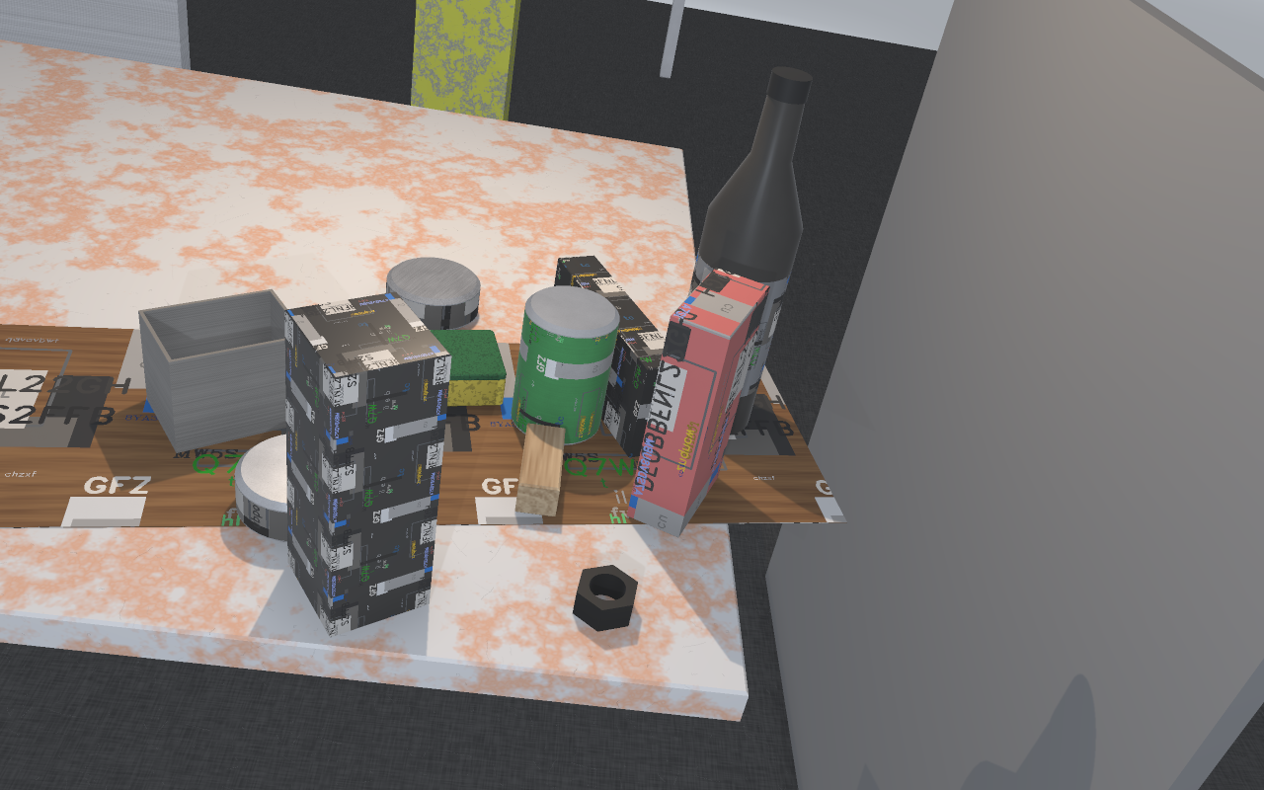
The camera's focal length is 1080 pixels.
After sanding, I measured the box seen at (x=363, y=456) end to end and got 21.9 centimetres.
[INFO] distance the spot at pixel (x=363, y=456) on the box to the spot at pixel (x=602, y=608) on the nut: 20.5 centimetres.
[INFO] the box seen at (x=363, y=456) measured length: 21.9 centimetres.
